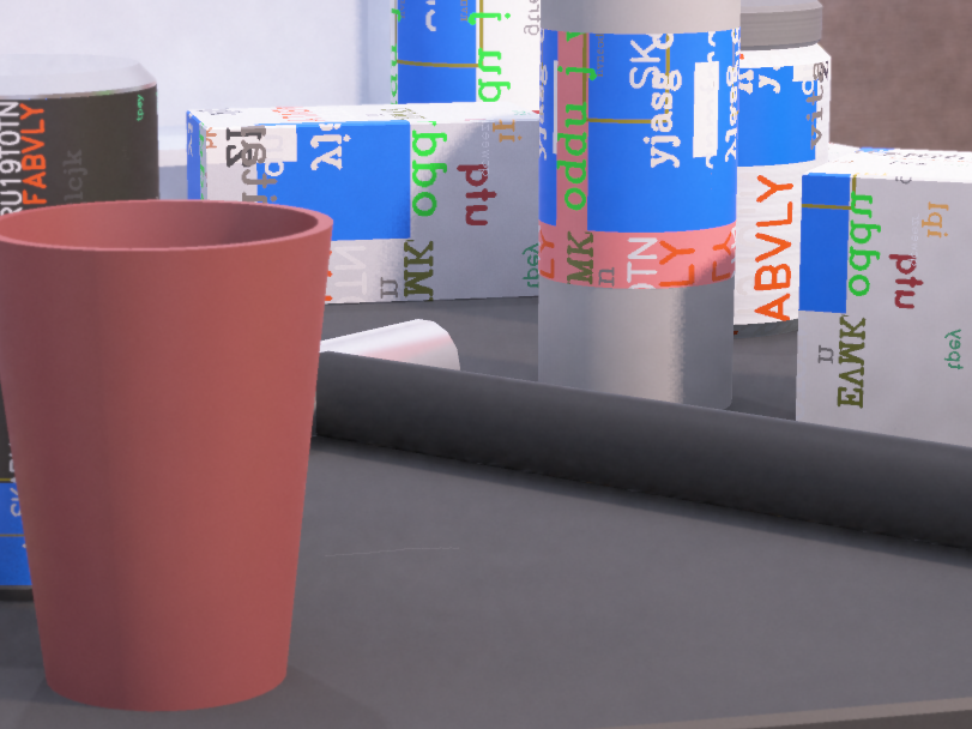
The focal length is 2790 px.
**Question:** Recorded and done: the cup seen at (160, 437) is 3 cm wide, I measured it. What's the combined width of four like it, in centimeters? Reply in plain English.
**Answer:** That would be 12 cm.

